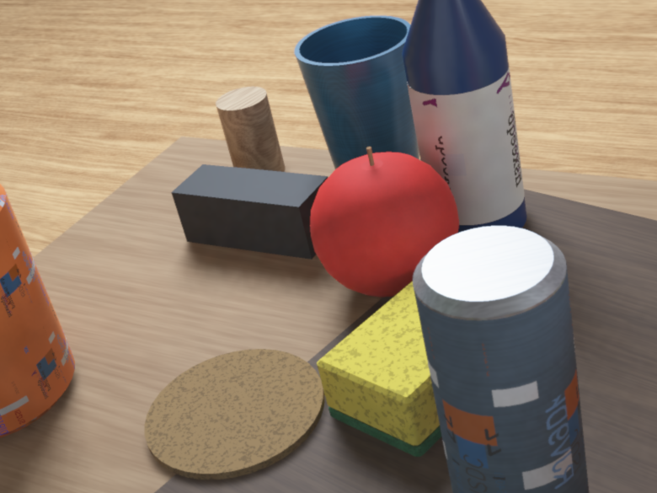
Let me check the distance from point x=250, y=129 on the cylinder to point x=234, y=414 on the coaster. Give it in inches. 9.6 inches
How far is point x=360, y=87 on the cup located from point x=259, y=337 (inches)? 6.2 inches
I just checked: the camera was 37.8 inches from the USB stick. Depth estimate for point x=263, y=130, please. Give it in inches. 28.5 inches
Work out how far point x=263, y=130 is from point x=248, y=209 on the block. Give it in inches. 3.6 inches
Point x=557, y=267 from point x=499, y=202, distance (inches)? 9.8 inches
